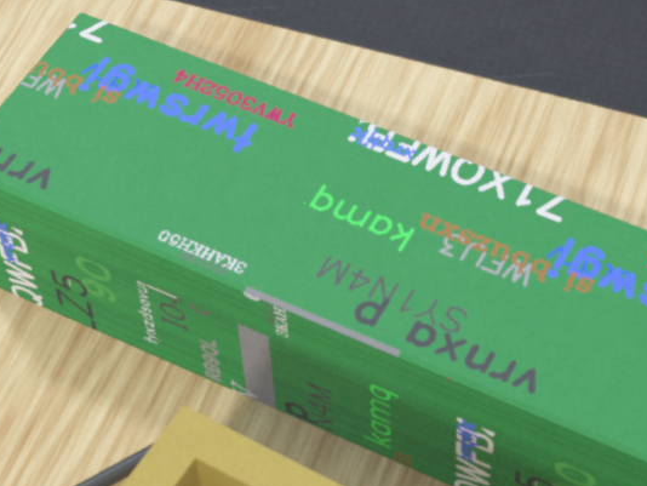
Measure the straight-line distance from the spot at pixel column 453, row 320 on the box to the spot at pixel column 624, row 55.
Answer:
about 119.3 centimetres
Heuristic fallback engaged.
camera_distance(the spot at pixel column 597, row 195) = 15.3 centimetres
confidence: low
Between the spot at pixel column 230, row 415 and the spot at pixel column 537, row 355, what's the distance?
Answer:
about 6.9 centimetres
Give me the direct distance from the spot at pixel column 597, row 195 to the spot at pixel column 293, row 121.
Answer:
about 7.3 centimetres
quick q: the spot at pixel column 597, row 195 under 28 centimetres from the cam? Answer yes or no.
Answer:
no
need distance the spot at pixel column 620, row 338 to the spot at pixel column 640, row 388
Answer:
about 1.1 centimetres
